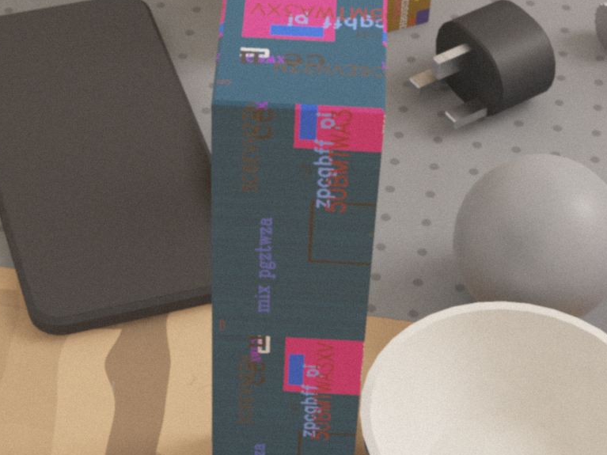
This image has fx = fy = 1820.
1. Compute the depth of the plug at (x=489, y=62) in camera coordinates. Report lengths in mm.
657 millimeters
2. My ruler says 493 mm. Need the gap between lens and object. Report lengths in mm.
493 millimeters
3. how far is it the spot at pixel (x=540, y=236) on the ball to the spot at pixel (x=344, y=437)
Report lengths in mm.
83 millimeters
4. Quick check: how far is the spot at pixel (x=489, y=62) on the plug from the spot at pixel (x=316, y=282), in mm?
172 millimeters
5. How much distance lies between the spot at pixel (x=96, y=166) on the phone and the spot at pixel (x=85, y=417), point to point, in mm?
79 millimeters
